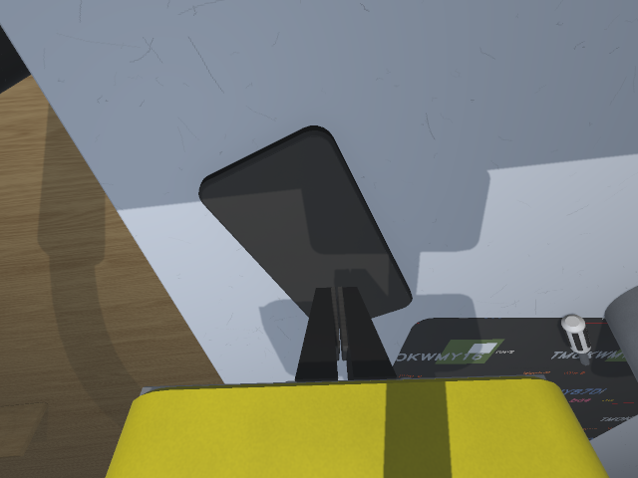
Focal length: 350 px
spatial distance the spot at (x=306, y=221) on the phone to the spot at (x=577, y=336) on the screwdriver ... 239mm.
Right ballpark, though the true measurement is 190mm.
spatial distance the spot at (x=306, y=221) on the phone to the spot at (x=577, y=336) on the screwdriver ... 190mm.
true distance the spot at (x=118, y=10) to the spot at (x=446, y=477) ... 138mm.
